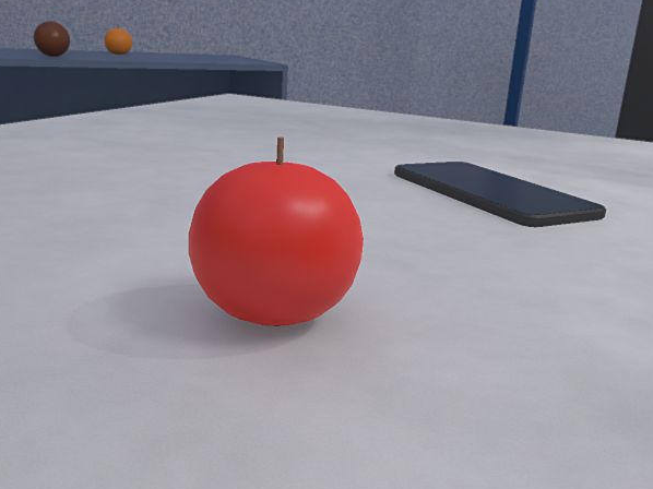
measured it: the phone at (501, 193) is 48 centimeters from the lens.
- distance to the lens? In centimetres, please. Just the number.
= 48
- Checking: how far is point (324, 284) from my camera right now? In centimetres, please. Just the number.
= 25
